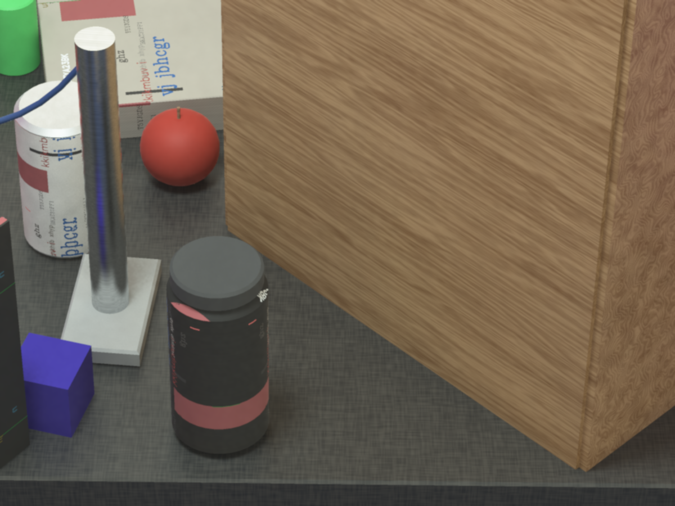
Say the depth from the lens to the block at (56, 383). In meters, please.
1.76 m
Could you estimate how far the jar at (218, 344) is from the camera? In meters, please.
1.7 m
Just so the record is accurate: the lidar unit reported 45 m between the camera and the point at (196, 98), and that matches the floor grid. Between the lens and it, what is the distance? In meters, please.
45 m can't be right. It looks like about 2.02 m.
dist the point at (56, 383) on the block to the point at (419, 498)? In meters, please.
0.26 m
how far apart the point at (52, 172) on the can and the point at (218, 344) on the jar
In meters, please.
0.24 m
